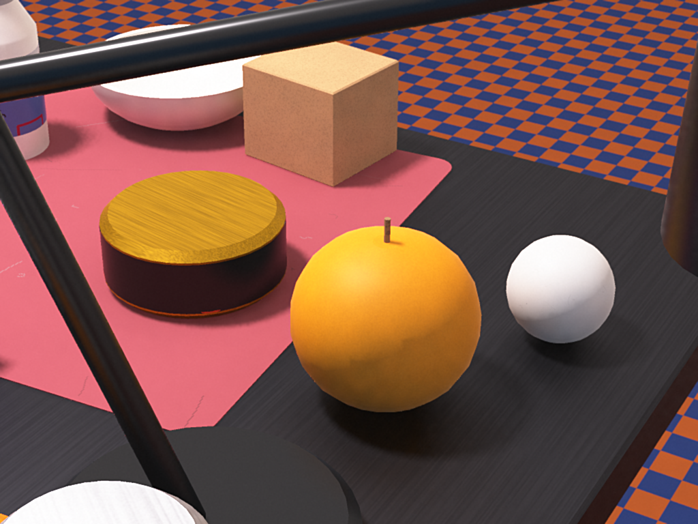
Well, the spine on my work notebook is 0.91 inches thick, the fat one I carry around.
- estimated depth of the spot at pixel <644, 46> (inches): 104.8
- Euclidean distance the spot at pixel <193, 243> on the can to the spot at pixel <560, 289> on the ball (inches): 6.3
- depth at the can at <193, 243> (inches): 24.1
